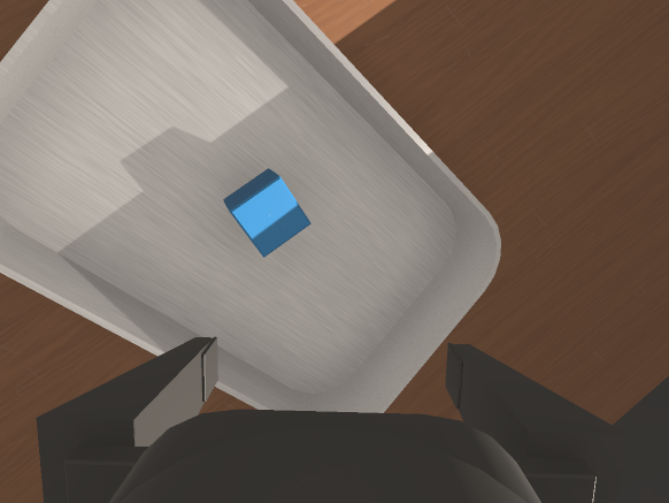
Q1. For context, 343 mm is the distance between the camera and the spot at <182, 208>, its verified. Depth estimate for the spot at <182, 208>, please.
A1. 343 mm.

